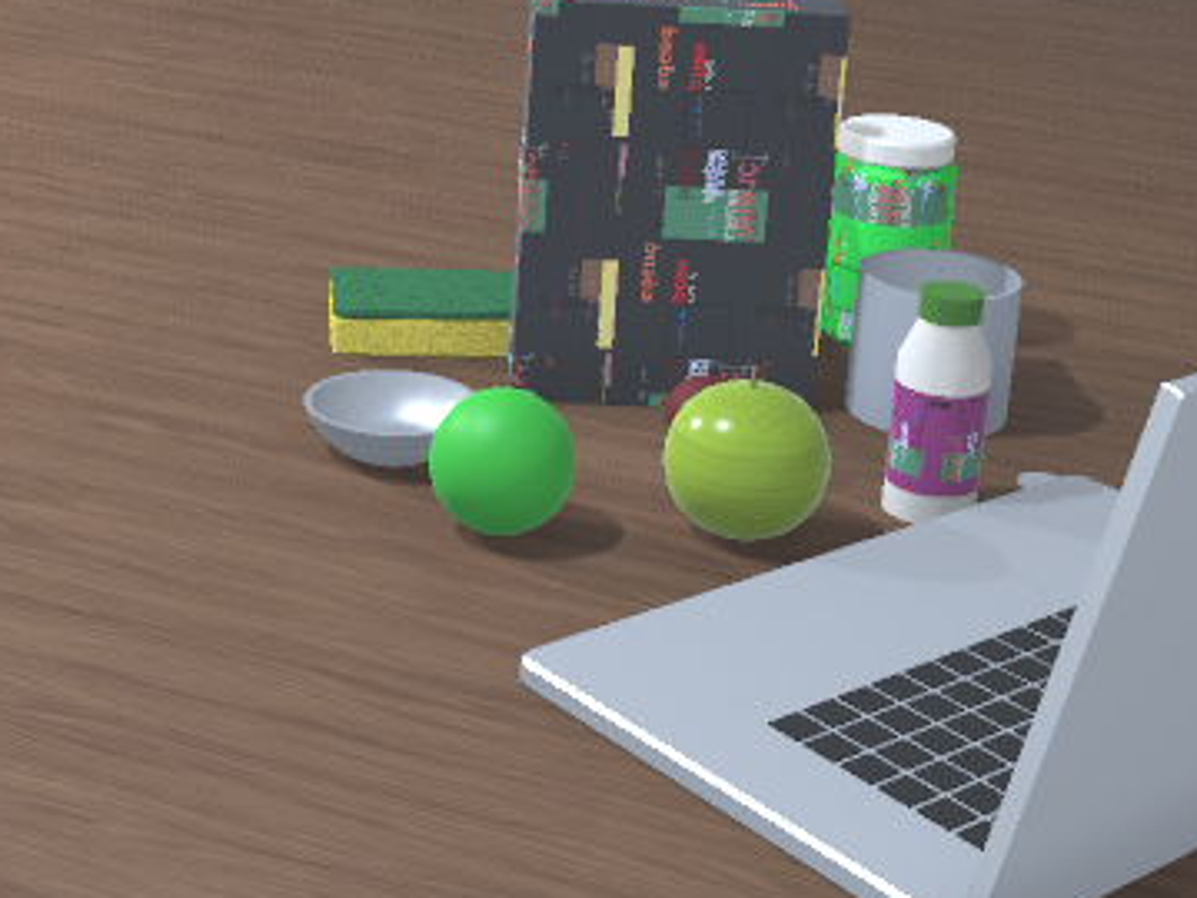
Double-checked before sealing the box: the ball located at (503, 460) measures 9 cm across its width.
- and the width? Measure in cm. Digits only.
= 9
